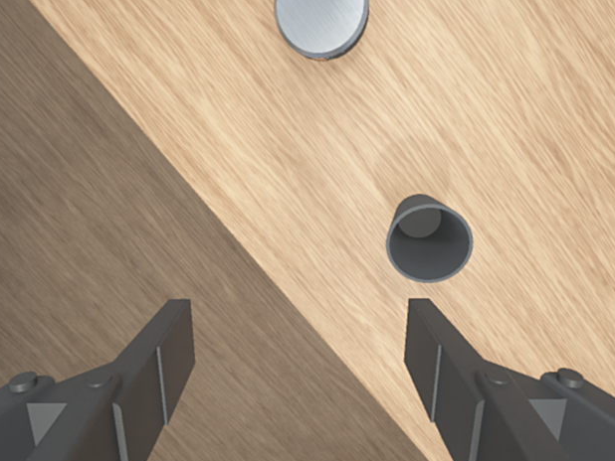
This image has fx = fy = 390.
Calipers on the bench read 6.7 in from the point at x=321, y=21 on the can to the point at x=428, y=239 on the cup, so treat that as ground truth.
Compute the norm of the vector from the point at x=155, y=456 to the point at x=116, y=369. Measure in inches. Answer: roughly 56.2 in
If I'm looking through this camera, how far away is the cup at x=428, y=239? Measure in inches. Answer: roughly 11.5 in
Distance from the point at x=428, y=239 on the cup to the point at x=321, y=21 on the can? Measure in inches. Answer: 6.7 in
